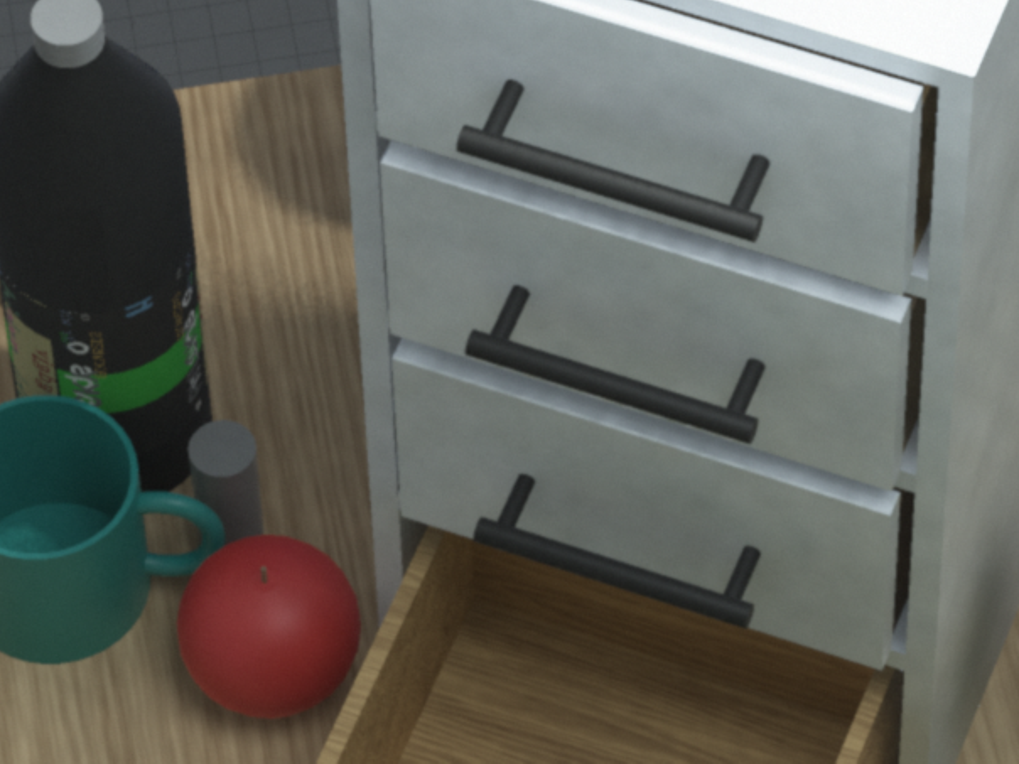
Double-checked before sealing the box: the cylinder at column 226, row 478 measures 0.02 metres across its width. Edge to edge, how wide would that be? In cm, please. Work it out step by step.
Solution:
Actual size: about 2.0 cm, as given
There's nothing to calculate: the width is 2.0 cm.
